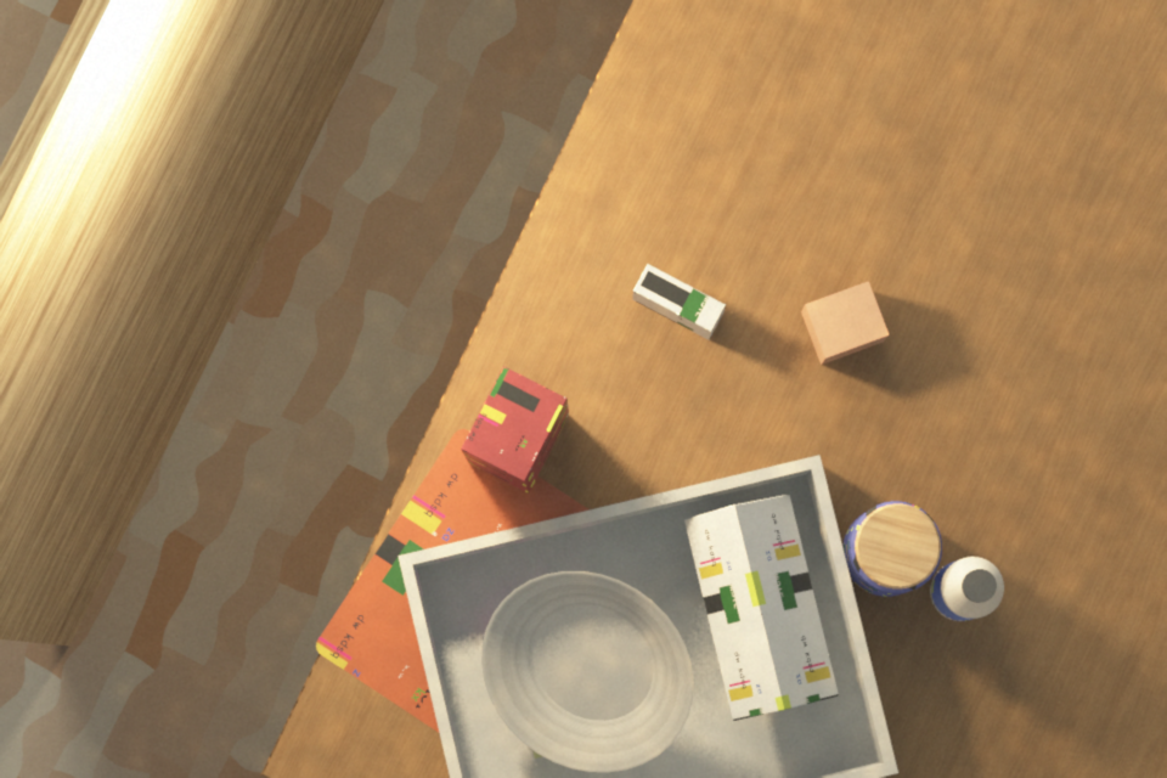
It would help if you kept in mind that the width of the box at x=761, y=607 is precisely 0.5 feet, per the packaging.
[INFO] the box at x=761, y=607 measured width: 0.5 feet.
